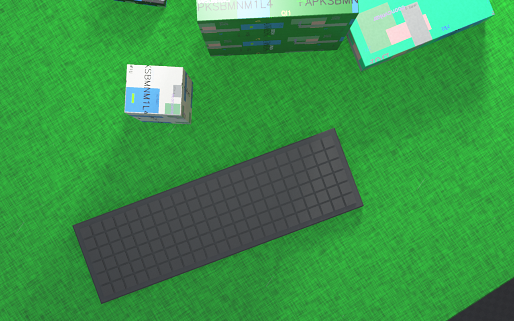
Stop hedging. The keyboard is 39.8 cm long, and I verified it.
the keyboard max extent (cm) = 39.8
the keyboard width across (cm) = 11.9
